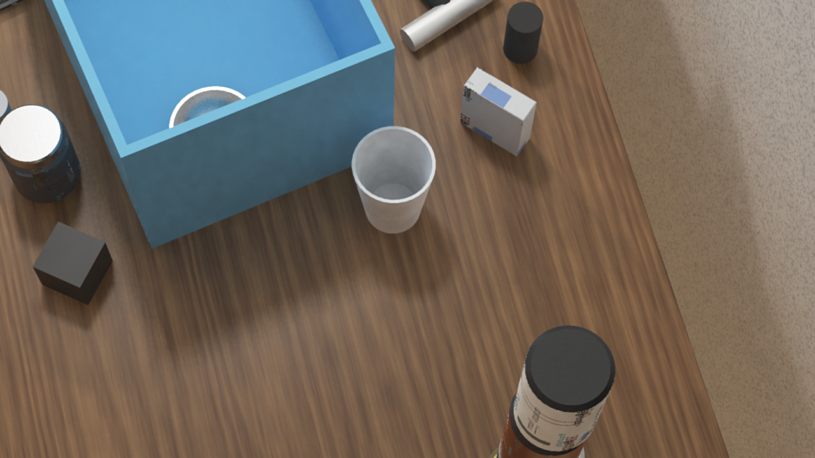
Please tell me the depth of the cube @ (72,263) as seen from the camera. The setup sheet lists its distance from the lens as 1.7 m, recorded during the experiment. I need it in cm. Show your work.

Depth = 170.0 cm (from the question)
Answer: 170.0 cm
